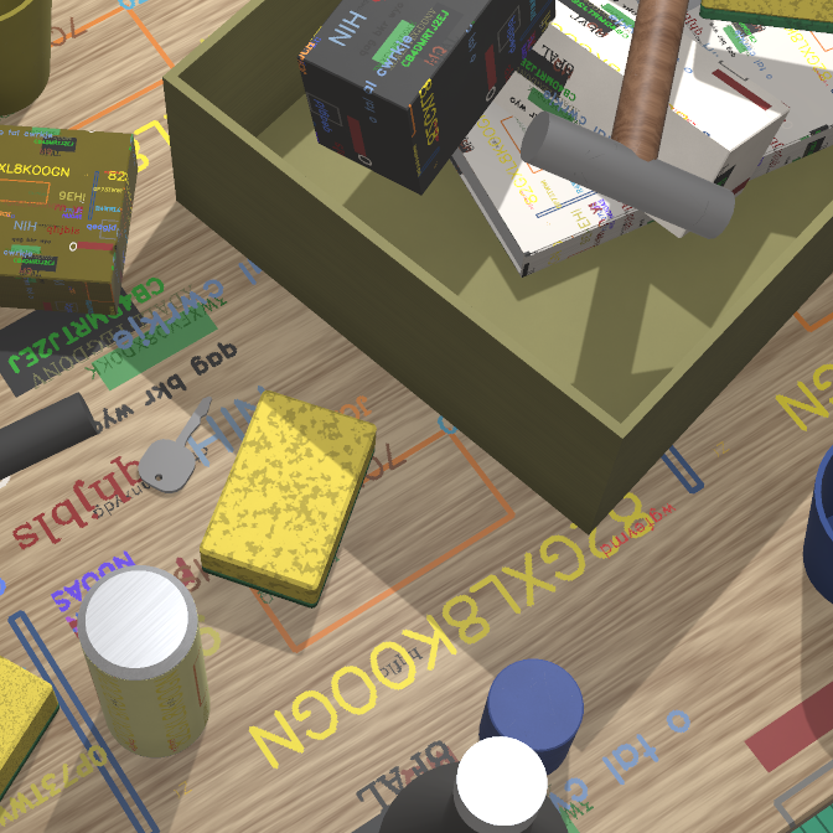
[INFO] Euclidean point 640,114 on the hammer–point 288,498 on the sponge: 0.26 m
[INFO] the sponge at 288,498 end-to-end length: 0.1 m
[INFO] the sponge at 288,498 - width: 0.07 m
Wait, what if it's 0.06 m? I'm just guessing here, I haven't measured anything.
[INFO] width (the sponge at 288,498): 0.07 m
